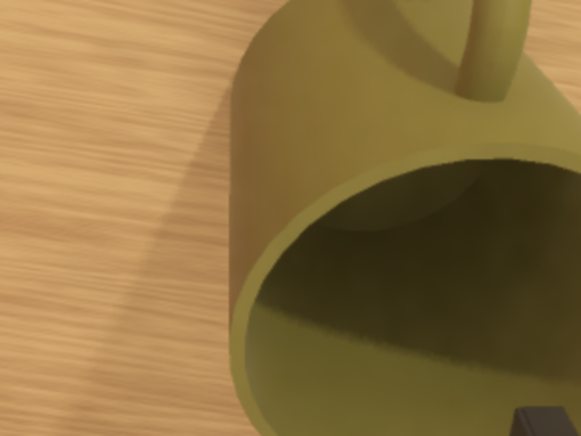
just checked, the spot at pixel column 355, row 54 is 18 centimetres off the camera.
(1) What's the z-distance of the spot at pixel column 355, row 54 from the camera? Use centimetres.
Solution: 18
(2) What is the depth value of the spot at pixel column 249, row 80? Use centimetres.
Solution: 21.9
